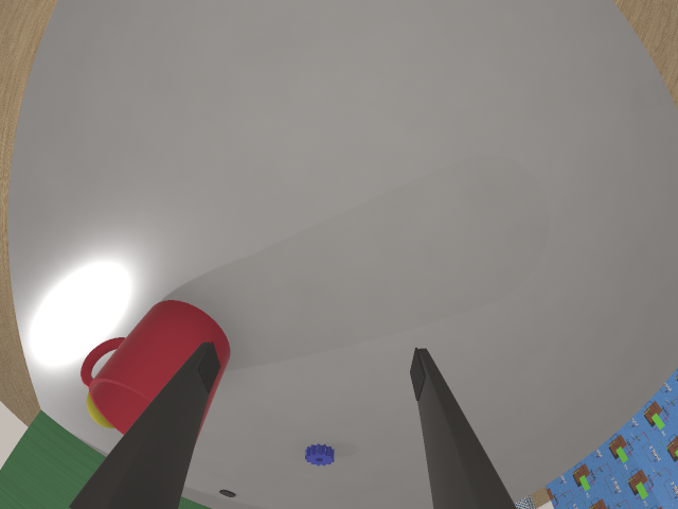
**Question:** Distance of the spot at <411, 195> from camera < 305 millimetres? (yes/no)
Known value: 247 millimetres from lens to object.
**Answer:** Yes

